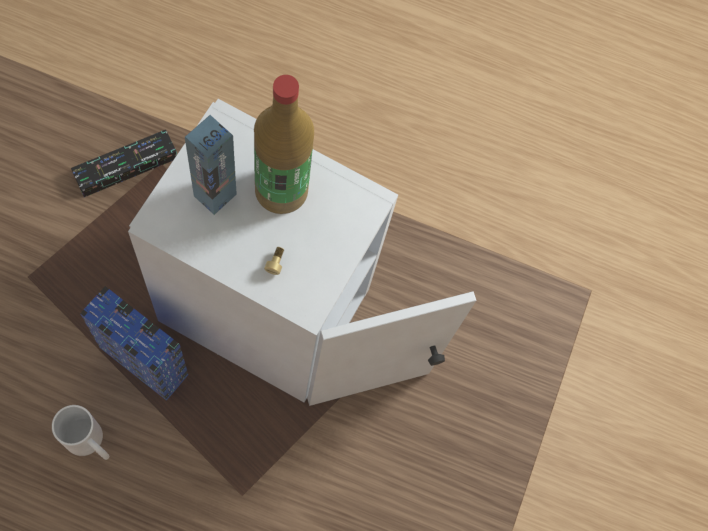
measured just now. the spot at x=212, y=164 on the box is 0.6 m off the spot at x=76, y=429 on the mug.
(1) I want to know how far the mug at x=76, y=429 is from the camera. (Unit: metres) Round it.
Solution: ~1.6 m.
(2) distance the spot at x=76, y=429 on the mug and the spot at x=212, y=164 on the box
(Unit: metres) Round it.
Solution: 0.6 m.
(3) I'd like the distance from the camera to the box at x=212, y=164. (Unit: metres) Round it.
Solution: ~1.1 m.
